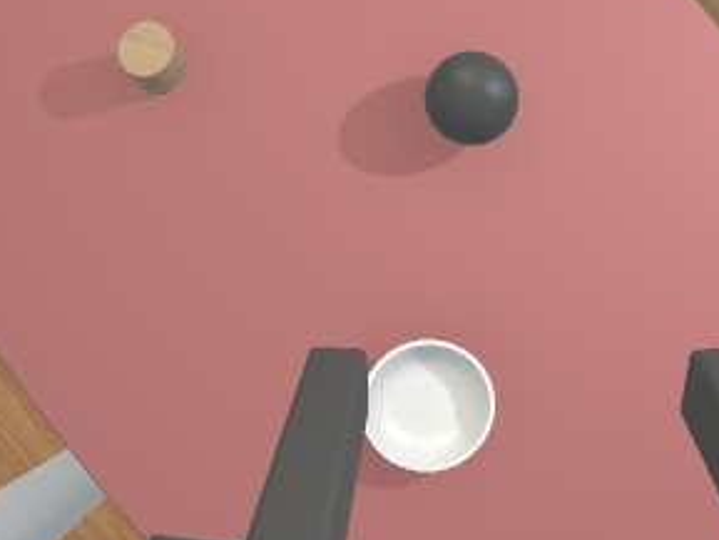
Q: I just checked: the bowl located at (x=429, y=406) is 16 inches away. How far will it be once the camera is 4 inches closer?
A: 12 inches
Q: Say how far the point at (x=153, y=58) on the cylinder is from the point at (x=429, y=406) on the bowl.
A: About 9.3 inches
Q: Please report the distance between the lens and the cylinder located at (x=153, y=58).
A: About 14.6 inches
